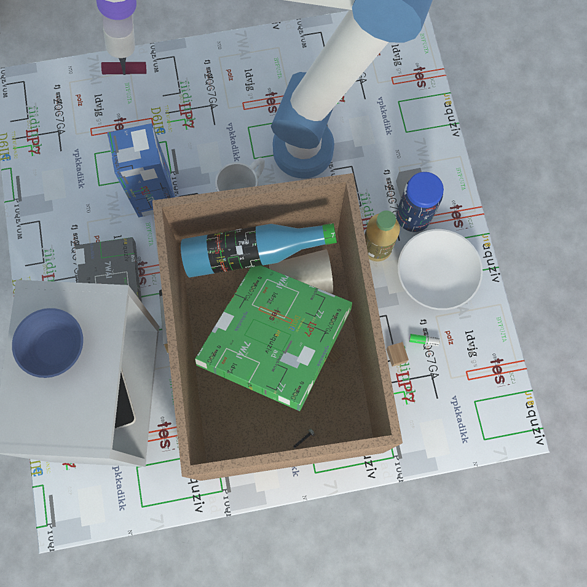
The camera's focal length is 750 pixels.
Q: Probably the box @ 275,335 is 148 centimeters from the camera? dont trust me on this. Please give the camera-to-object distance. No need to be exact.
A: The scene depth at the box @ 275,335 is 110 centimeters.
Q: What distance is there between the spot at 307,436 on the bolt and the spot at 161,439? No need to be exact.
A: Between the spot at 307,436 on the bolt and the spot at 161,439, the distance is 24 centimeters.
